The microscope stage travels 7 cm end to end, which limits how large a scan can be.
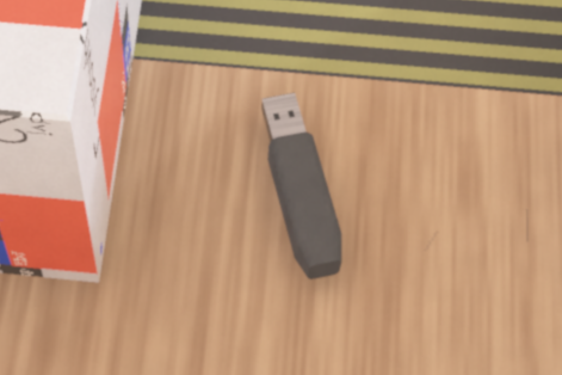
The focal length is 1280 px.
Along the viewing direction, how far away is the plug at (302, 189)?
29 cm

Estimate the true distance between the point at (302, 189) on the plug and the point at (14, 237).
7 cm

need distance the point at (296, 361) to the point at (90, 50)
9 cm

